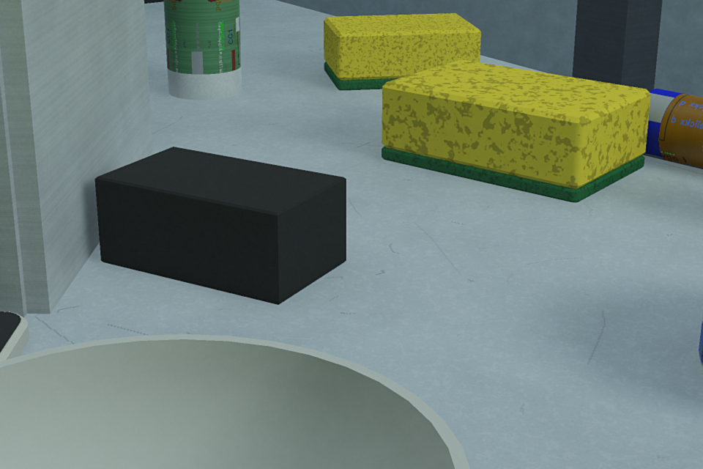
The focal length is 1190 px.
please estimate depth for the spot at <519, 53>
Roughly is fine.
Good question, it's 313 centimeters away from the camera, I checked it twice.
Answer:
313 centimeters
